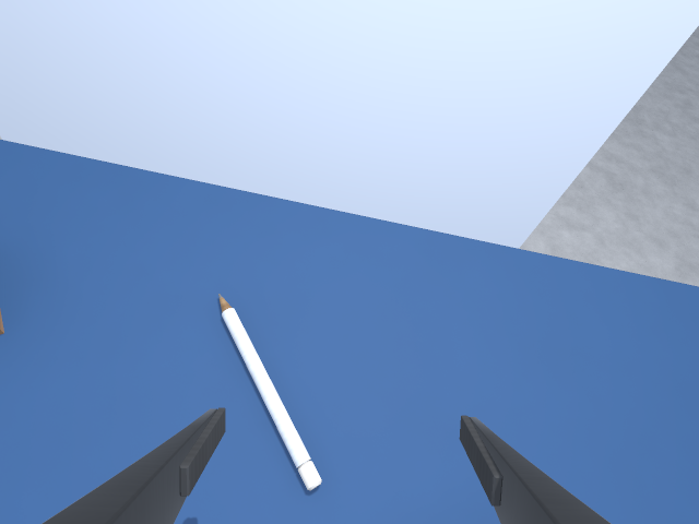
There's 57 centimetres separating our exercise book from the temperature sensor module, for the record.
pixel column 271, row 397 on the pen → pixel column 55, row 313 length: 12.5 centimetres
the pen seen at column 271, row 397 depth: 21.4 centimetres
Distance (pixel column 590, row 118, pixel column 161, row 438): 56.9 centimetres
